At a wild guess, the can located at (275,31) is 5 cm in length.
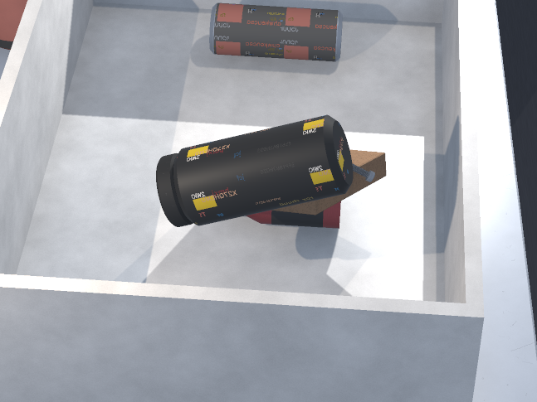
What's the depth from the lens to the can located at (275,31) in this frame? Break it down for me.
Physical span ≈ 13.3 cm
Edges: (210, 28), (341, 36)
Span in the image = sqrt((341 - 210)^2 + (36 - 28)^2) = 131 px
Focal length ≈ 1610 px
Distance from the camera = focal length * physical span / span in the image = 1610 * 13.3 / 131 = 163.5 cm
